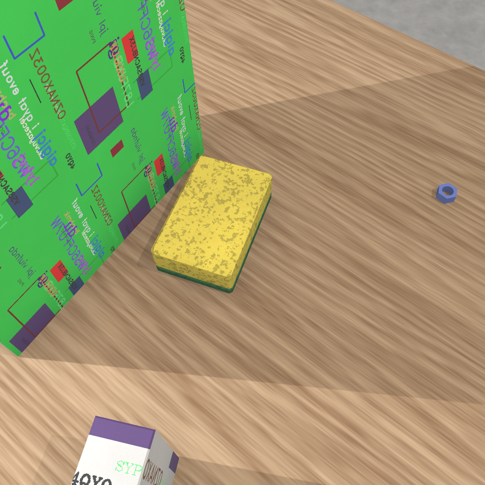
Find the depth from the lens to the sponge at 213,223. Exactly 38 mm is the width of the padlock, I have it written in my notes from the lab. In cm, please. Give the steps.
Physical size ≈ 6.0 cm
Edges: (173, 205), (254, 238)
Apparent size = sqrt((254 - 173)^2 + (238 - 205)^2) = 87 px
Focal length ≈ 530 px
Distance from the camera = focal length * physical size / apparent size = 530 * 6.0 / 87 = 36.6 cm
